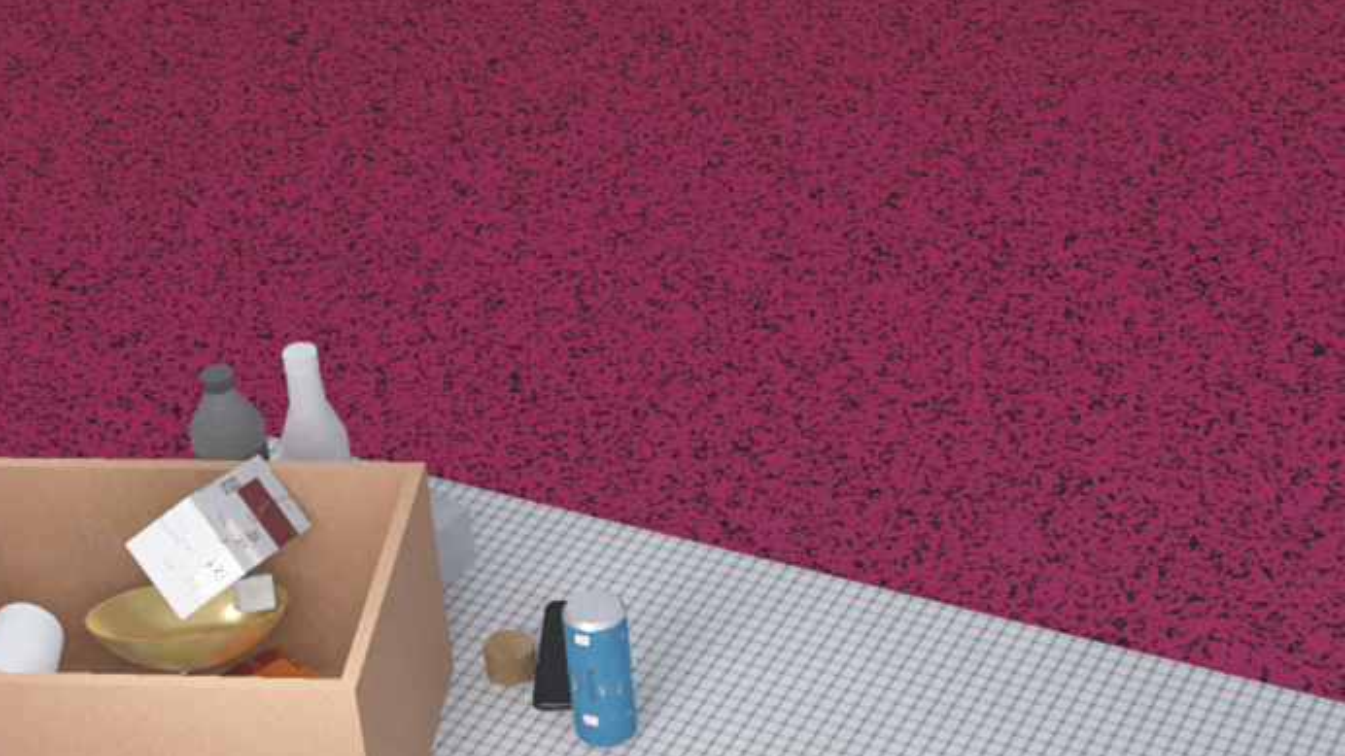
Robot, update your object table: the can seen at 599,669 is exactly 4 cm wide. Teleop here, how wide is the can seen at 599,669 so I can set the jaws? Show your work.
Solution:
Actual span = 4.0 cm (your figure)
There's nothing to calculate: the width is 4.0 cm.
